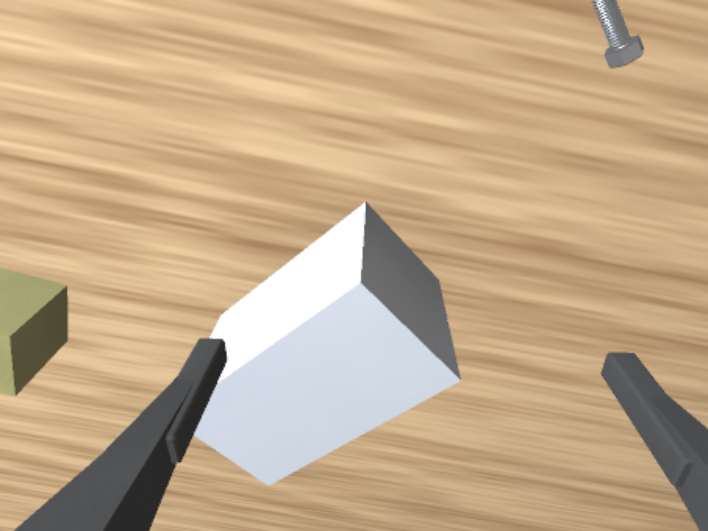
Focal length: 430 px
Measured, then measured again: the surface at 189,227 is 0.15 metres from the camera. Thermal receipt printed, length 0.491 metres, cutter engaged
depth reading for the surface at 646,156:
0.128 metres
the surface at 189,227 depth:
0.15 metres
